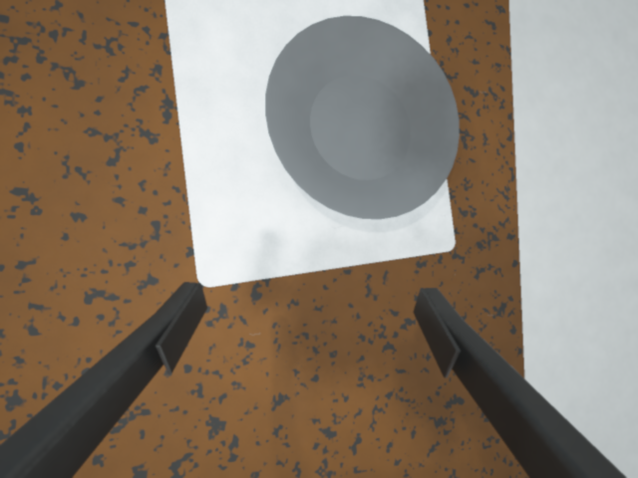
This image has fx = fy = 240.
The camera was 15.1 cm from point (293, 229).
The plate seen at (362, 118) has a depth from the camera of 16 cm.
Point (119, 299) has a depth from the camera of 13 cm.
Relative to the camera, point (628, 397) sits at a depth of 122.8 cm.
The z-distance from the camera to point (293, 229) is 15.1 cm.
